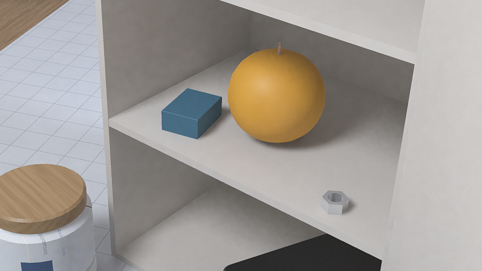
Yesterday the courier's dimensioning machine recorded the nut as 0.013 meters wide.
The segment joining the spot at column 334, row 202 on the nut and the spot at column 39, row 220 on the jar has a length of 0.169 meters.
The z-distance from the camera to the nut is 0.378 meters.
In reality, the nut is 0.013 meters wide.
